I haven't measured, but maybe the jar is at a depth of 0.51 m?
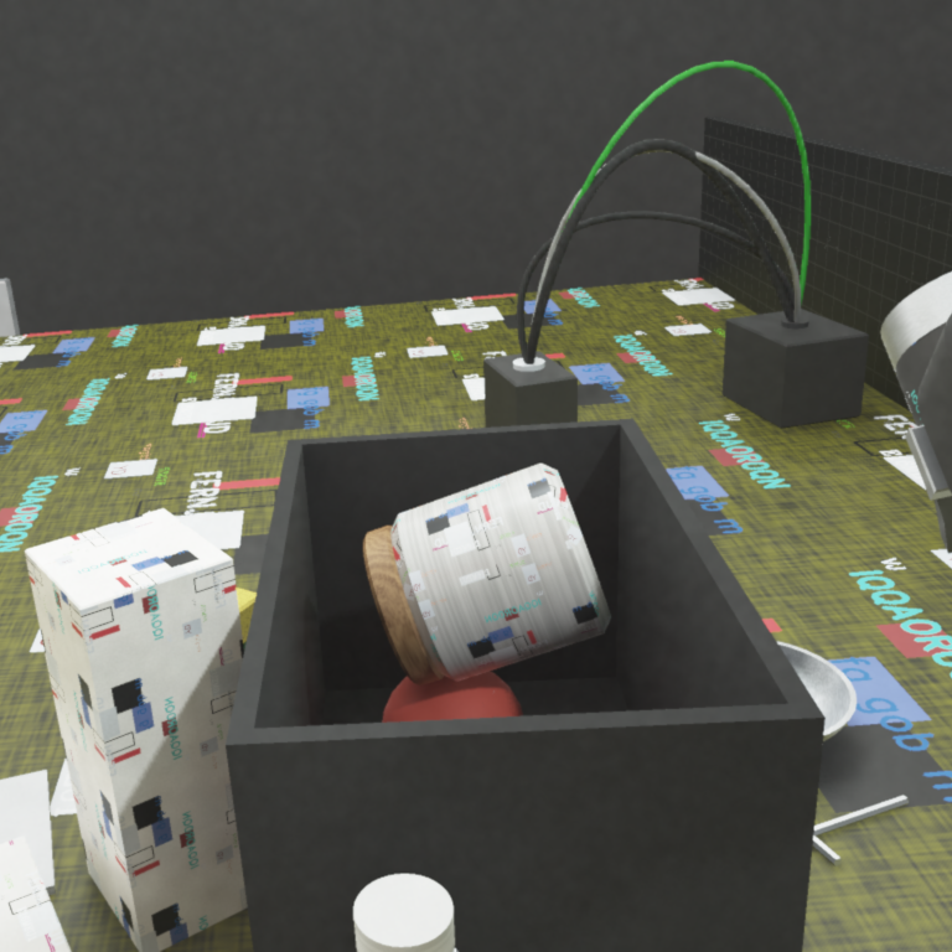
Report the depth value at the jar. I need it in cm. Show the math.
Actual size ≈ 10.0 cm
Edge pixels: (379, 617), (584, 544)
Size in pixels = √((584 - 379)² + (617 - 544)²) = 218 px
Focal length ≈ 1130 px
Distance = focal length × actual size / size in pixels = 1130 × 10.0 / 218 = 51.8 cm
